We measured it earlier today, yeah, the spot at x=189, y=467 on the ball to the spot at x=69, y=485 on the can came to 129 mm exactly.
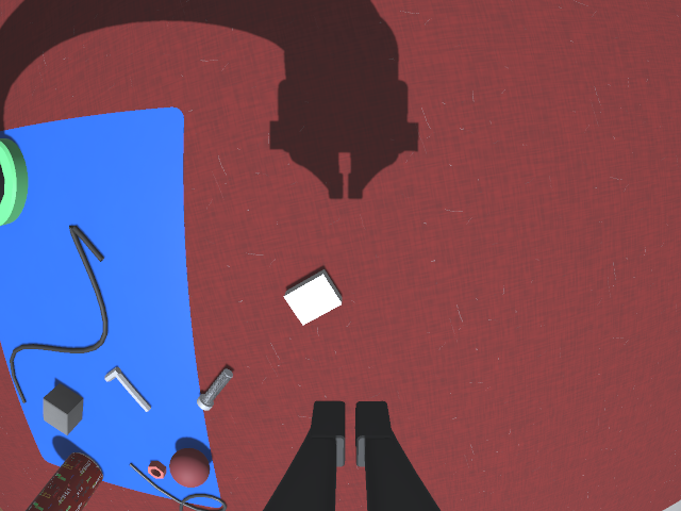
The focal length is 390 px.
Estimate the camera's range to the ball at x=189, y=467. 237 mm.
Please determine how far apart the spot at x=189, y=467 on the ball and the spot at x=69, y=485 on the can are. 129 mm
